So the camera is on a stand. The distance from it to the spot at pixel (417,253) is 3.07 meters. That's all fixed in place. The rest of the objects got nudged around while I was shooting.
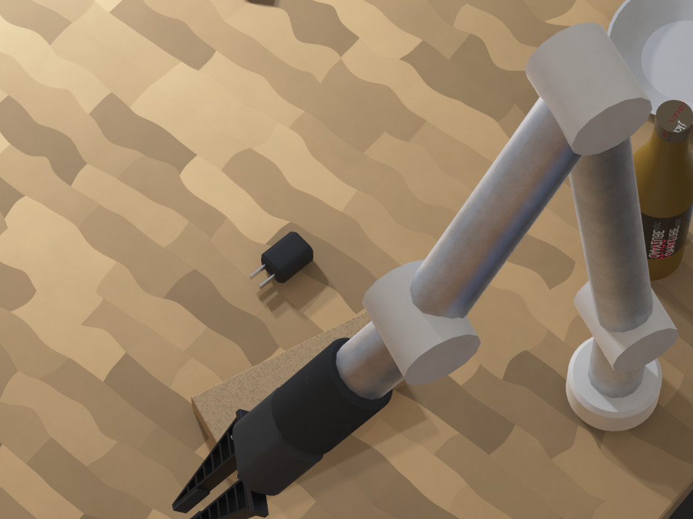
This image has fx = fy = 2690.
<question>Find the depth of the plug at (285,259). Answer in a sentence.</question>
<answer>The depth of the plug at (285,259) is 3.03 meters.</answer>
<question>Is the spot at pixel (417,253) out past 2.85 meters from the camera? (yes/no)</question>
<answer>yes</answer>
